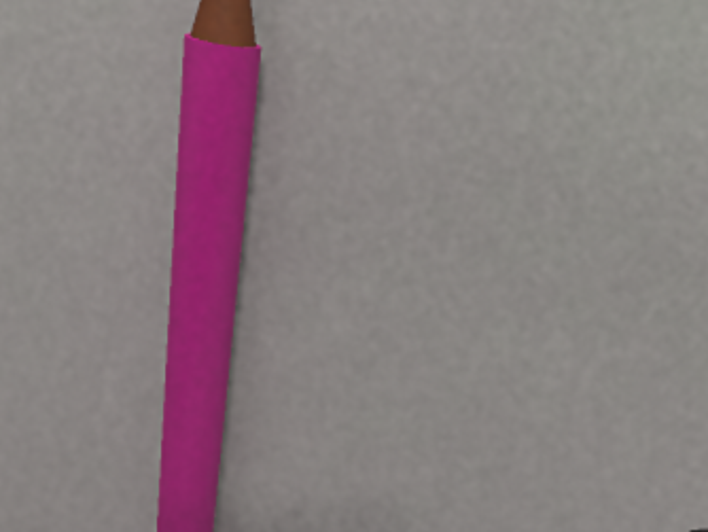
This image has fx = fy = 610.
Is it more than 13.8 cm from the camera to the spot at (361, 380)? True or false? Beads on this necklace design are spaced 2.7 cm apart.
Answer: False.
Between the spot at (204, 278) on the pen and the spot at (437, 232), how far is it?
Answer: Approx. 3.6 cm.
